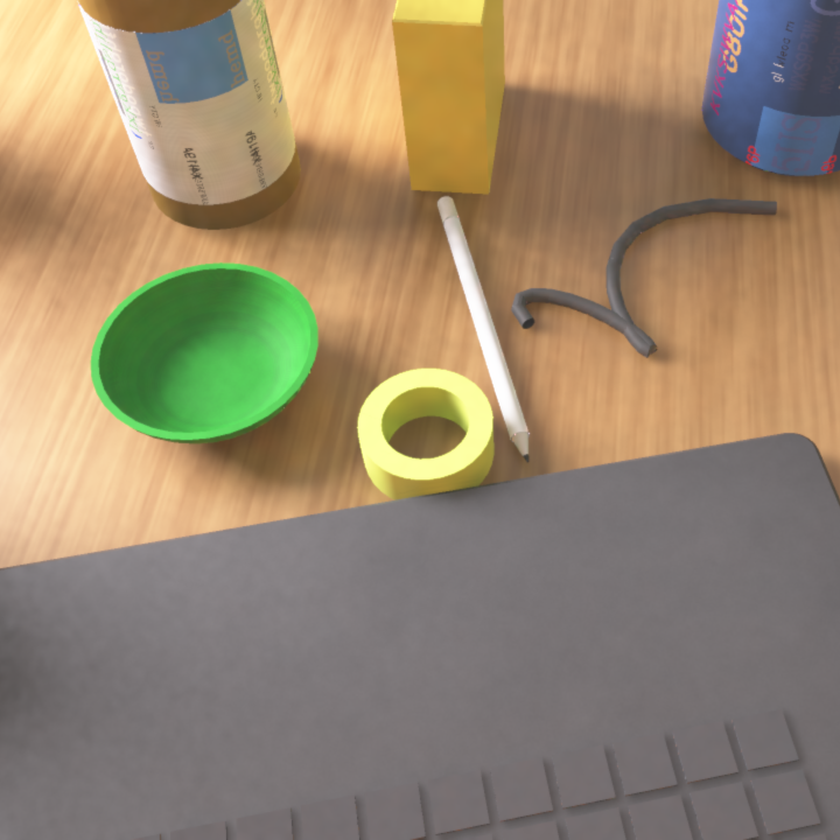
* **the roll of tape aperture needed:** 4.7 centimetres
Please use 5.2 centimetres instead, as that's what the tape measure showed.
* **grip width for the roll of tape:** 5.2 centimetres
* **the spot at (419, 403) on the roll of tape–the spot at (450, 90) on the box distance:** 14.4 centimetres
